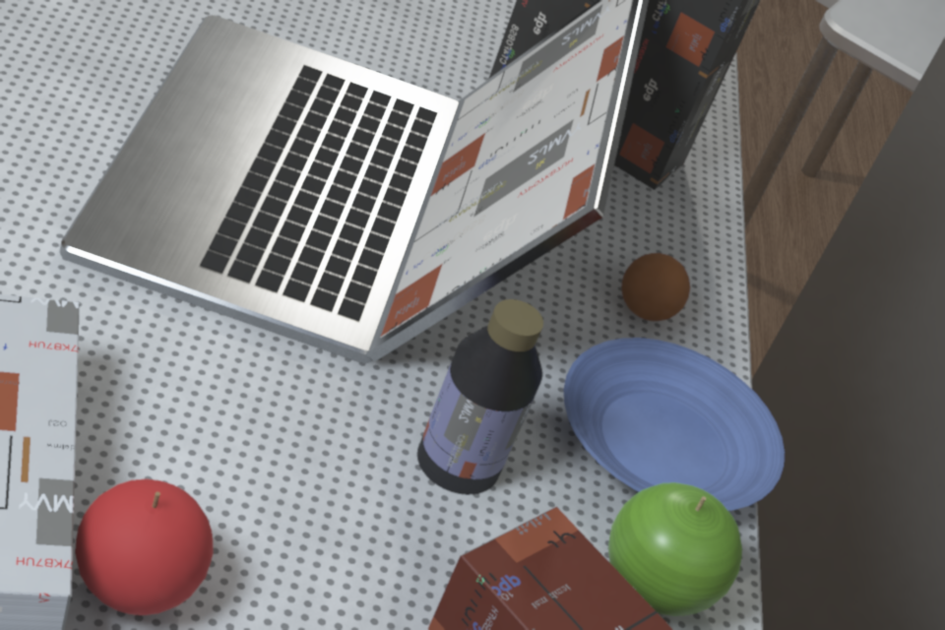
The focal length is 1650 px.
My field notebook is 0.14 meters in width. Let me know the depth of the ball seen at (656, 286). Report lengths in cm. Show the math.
Real size ≈ 4.8 cm
Edge pixels: (621, 287), (689, 287)
Size in the image = 689 - 621 = 68 px
Depth = focal length × real size / size in the image = 1650 × 4.8 / 68 = 116.5 cm
